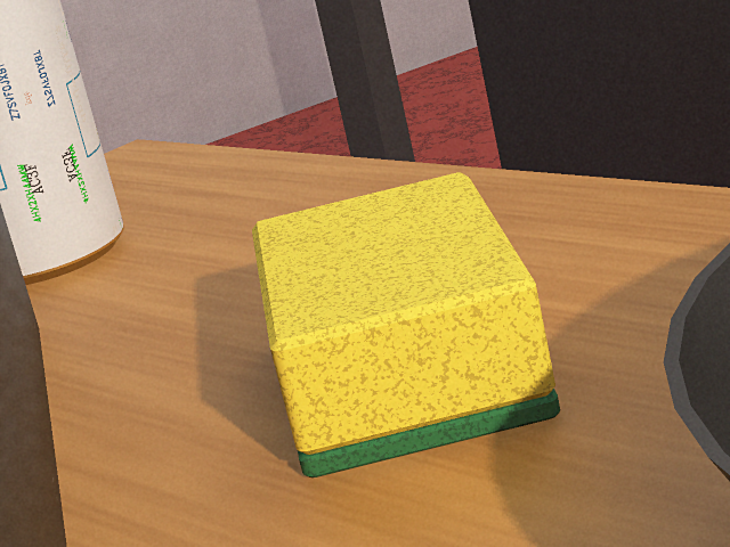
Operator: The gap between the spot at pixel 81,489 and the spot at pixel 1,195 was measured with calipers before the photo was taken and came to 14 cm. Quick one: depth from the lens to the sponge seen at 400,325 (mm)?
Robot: 304
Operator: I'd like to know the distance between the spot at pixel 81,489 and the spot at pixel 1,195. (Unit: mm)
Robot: 140
